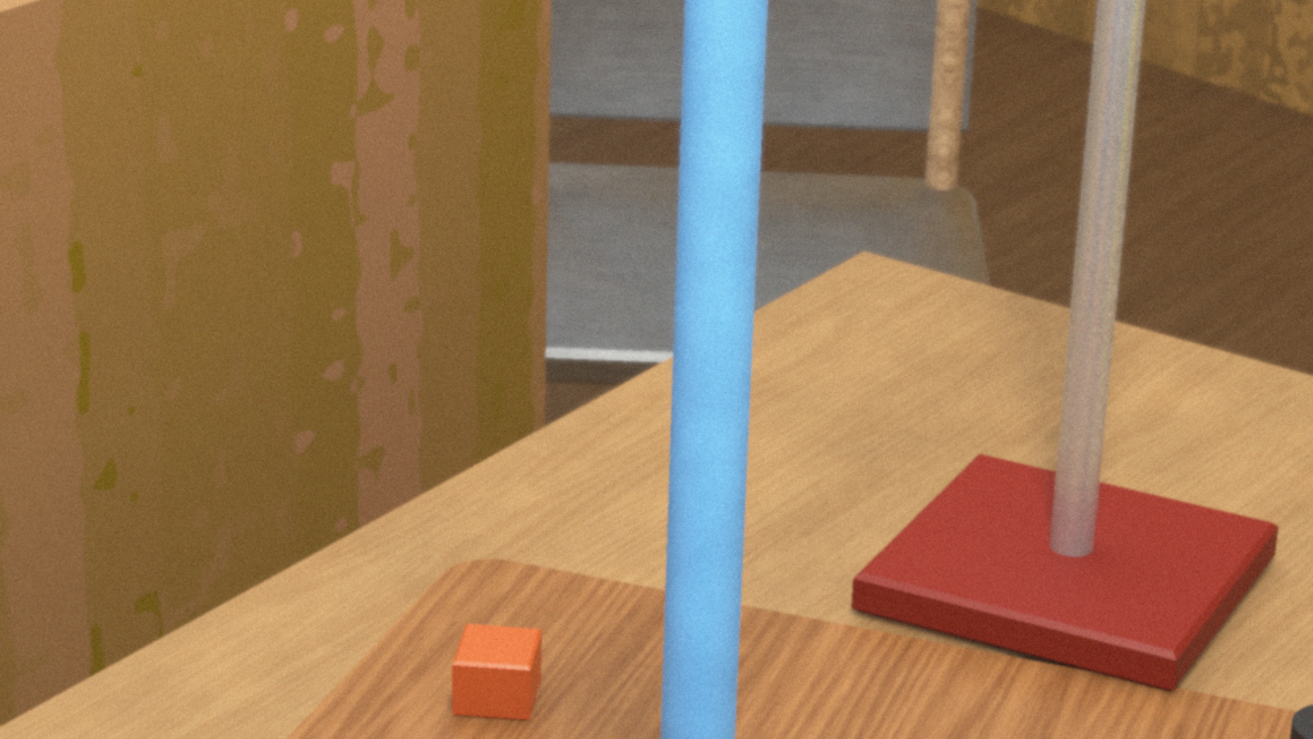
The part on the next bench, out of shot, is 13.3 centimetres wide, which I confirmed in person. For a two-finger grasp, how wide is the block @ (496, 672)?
2.7 centimetres

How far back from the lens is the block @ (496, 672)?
99.6 centimetres

